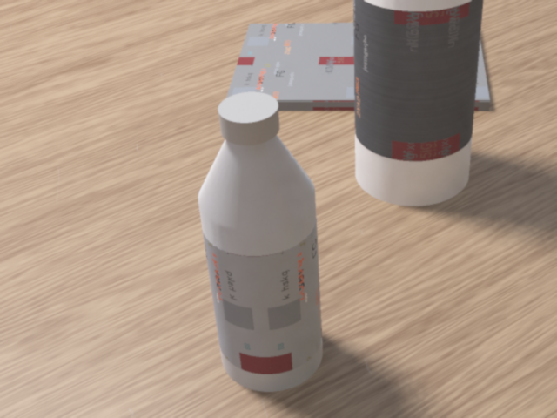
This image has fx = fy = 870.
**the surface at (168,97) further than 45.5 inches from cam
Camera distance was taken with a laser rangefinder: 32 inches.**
no

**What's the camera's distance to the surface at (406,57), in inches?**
22.9

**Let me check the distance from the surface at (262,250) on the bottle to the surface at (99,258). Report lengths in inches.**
8.5

